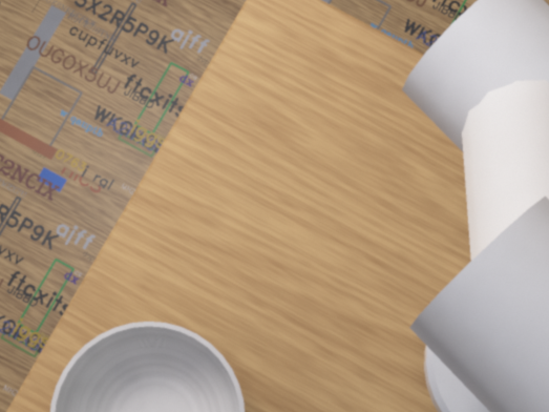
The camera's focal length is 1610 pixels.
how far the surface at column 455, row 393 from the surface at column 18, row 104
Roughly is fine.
About 35 inches.
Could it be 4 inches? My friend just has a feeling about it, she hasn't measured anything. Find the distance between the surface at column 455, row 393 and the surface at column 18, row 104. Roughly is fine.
About 35 inches.
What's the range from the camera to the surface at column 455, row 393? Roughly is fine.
About 39 inches.
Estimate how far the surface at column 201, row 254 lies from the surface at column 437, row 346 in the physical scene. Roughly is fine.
About 12 inches.
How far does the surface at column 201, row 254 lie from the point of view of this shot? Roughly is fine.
About 41 inches.
